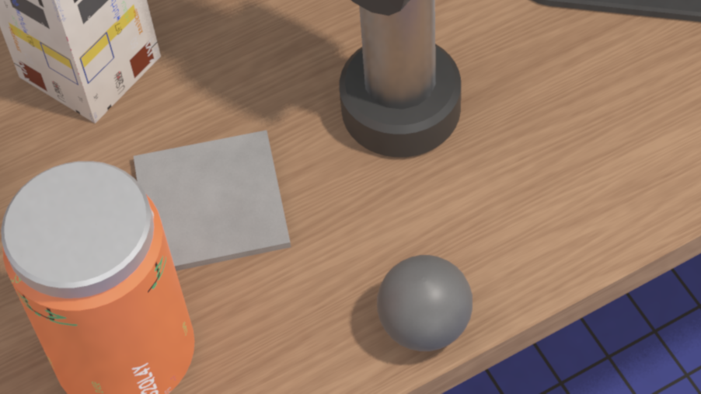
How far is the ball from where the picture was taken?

89.8 centimeters

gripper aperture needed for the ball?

5.5 centimeters

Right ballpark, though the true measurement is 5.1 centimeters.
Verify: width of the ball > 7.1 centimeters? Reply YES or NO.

NO

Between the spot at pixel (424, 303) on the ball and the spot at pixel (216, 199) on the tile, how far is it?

16 centimeters

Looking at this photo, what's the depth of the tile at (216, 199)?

91.6 centimeters

